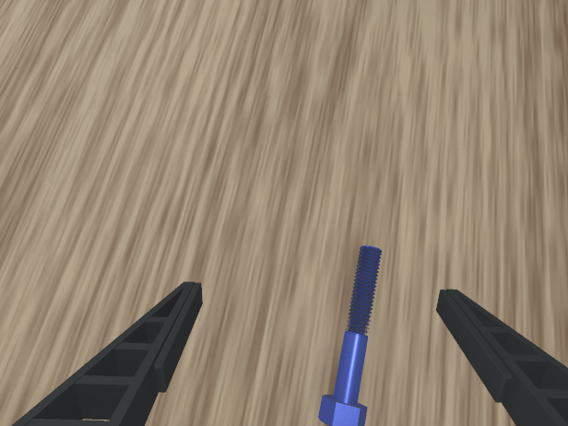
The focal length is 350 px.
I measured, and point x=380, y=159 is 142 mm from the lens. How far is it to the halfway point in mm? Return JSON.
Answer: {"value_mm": 71}
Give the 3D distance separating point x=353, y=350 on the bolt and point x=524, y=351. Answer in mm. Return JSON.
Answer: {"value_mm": 47}
